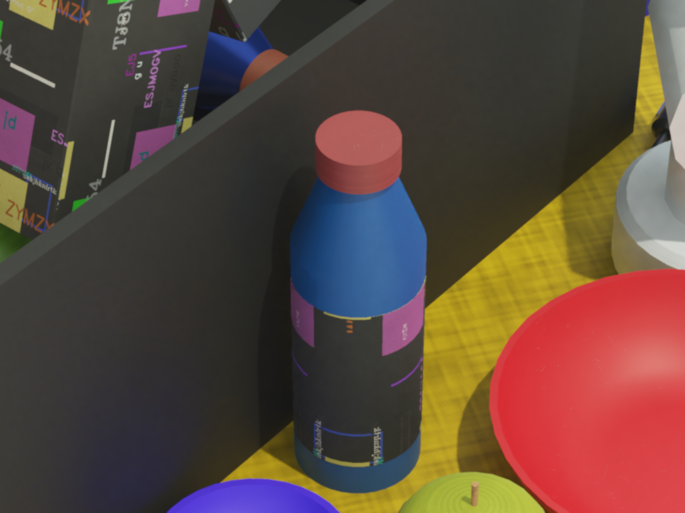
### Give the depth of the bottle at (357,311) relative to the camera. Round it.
34 in

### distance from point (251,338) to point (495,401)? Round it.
4 in

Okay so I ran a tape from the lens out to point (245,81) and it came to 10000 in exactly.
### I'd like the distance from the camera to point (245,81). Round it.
I think there's been a mix-up: it looks like 42 in, not 10000 in.

